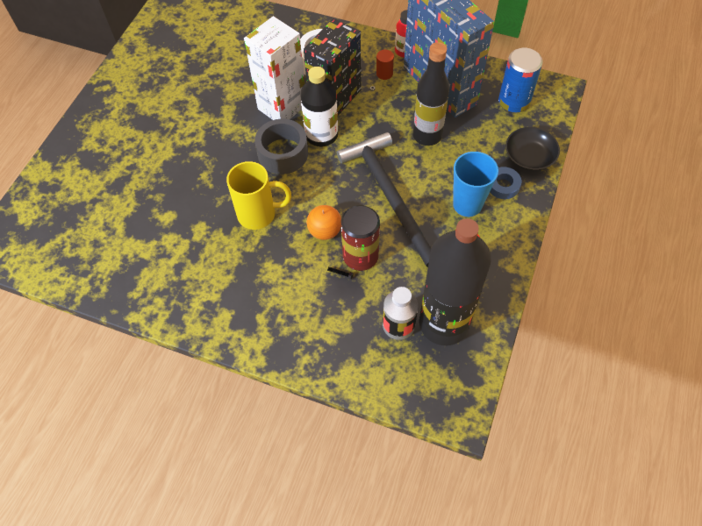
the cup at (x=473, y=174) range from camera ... 50.9 inches.
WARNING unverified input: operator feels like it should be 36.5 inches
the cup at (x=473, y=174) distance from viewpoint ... 50.9 inches.
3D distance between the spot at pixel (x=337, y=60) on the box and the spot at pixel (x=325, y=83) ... 2.3 inches.
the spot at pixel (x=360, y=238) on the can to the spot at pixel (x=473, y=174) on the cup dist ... 11.1 inches.
